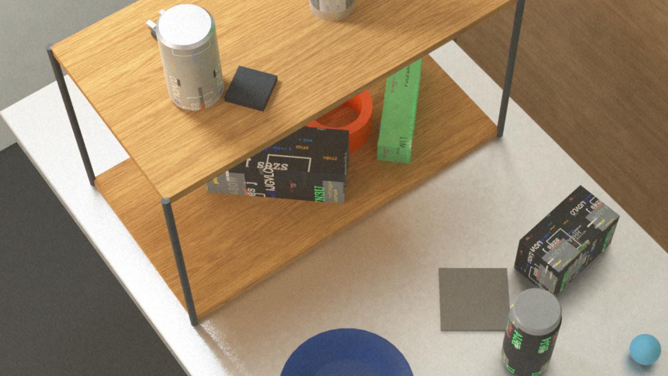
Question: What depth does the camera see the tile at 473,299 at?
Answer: ~1.72 m.

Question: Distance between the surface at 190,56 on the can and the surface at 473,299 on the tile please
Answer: ~0.54 m.

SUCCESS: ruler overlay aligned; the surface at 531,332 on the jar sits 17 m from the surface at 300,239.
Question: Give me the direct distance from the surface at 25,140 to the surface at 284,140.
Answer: ~0.4 m.

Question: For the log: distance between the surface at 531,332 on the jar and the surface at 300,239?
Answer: I think there's been a mix-up: it looks like 0.37 m, not 17 m.

